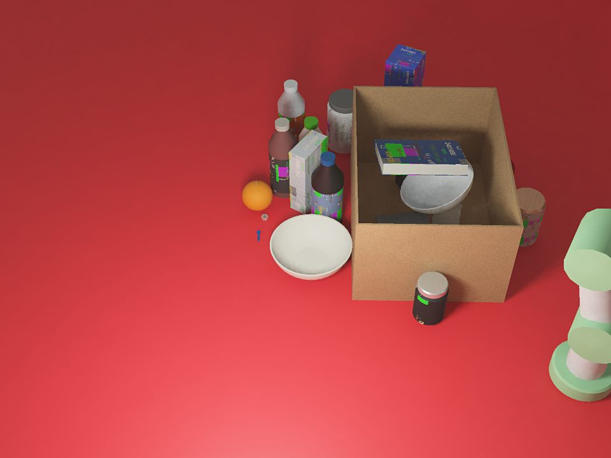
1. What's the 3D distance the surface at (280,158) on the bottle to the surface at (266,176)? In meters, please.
Roughly 0.14 metres in a straight line.
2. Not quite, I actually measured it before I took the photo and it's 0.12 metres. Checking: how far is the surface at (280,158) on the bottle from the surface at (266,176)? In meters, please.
The answer is 0.12 metres.
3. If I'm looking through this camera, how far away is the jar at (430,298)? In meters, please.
1.34 metres from the camera.
